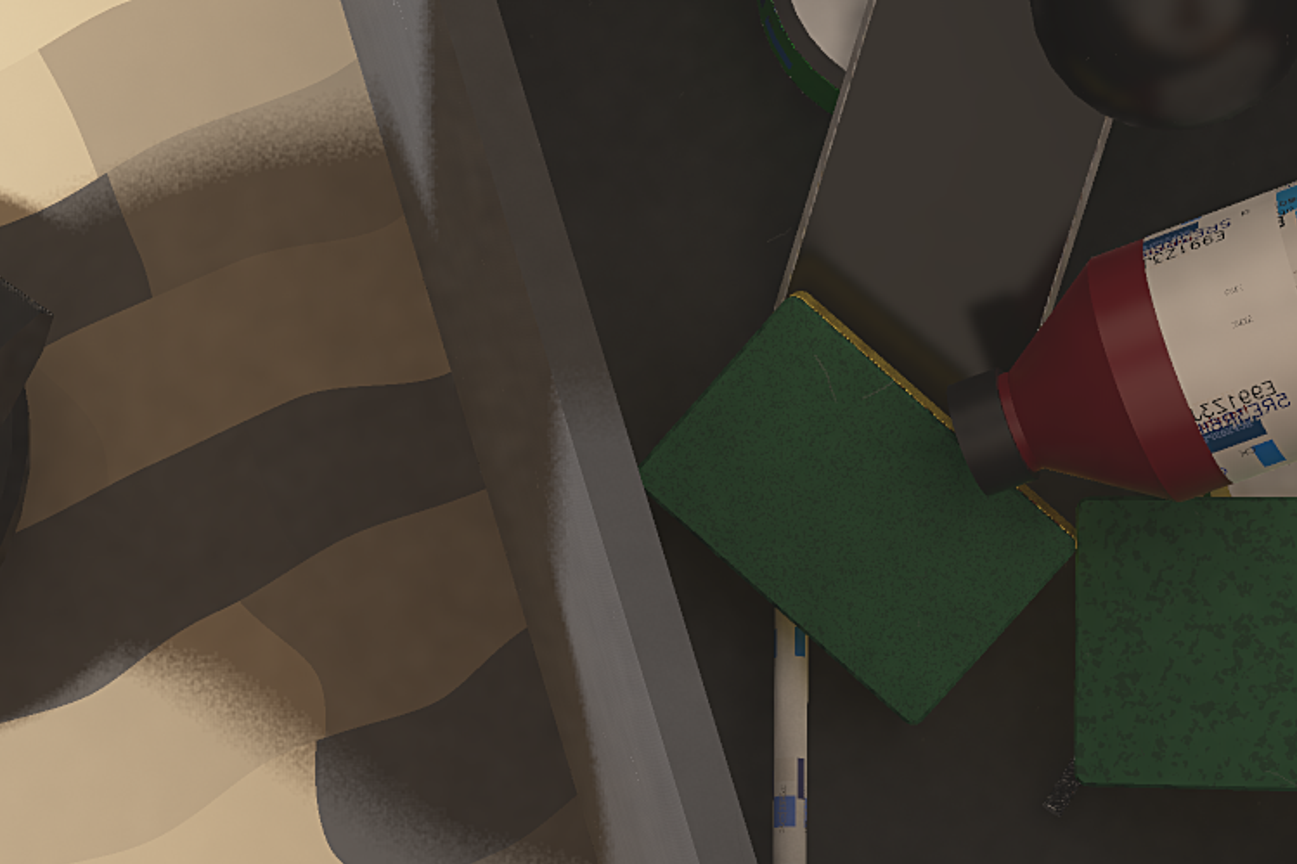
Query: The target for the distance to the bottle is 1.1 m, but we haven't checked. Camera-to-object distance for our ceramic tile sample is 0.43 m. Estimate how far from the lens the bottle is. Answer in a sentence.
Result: The z-distance from the camera to the bottle is 1.47 m.
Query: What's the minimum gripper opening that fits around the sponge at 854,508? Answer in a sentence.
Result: The span of the sponge at 854,508 from edge to edge is 0.07 m.
